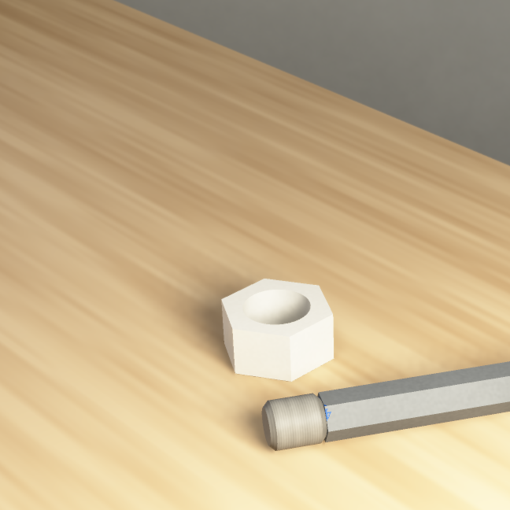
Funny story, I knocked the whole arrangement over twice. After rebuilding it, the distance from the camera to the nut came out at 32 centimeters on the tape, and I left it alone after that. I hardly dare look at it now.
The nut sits 32 centimeters from the camera.
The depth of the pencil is 30.8 centimeters.
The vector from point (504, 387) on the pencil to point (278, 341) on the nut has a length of 4.9 centimeters.
